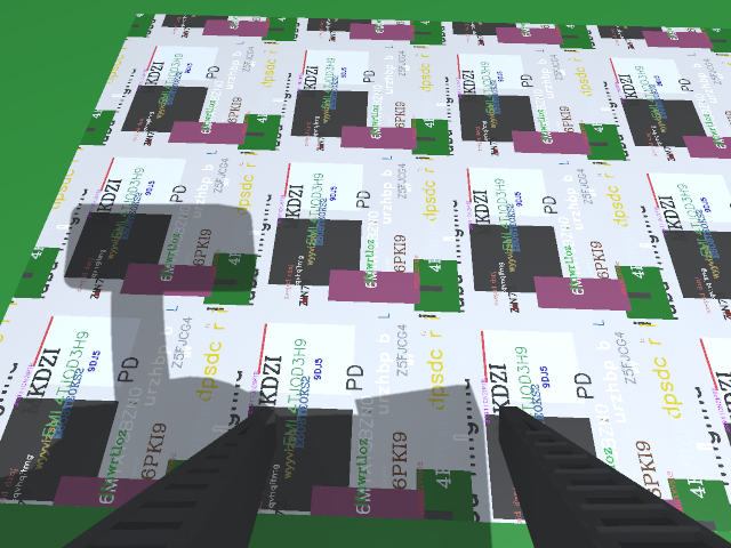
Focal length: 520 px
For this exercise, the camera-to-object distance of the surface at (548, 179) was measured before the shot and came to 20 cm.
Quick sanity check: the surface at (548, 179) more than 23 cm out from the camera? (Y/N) N
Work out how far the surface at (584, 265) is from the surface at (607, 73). approximately 10.6 cm
